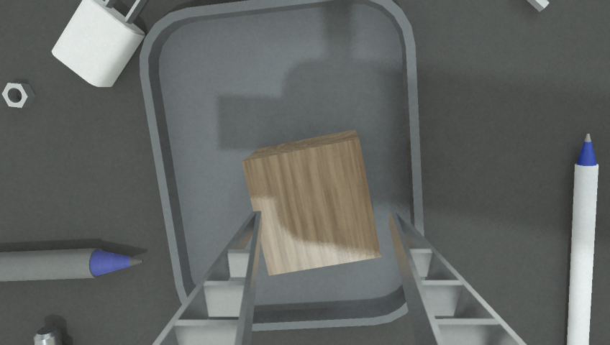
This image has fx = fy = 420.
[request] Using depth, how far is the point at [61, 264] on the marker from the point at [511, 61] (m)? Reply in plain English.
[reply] The point at [61, 264] on the marker and the point at [511, 61] are 0.269 m apart.
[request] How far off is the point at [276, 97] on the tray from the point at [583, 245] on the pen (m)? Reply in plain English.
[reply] The straight-line distance between the point at [583, 245] on the pen and the point at [276, 97] on the tray is 0.181 m.
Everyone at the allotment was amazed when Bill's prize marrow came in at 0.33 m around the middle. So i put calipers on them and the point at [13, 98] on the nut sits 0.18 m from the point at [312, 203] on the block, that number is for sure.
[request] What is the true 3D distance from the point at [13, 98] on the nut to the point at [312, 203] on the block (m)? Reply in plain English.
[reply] Going straight from the point at [13, 98] on the nut to the point at [312, 203] on the block covers 0.18 m.
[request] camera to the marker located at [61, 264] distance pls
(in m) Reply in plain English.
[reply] The camera is separated from the marker located at [61, 264] by 0.24 m.
